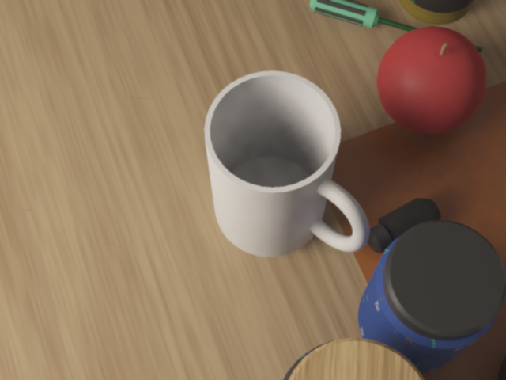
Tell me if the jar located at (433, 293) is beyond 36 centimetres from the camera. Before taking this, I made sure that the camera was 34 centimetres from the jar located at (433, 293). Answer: no
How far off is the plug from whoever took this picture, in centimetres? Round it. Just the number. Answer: 43
